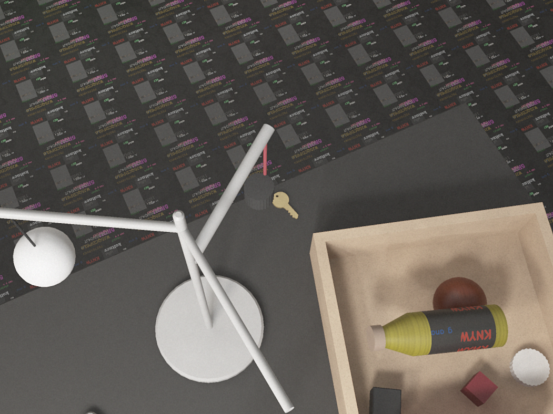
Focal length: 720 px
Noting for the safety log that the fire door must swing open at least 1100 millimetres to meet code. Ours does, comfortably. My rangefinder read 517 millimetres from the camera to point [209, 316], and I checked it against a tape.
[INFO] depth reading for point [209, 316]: 517 millimetres
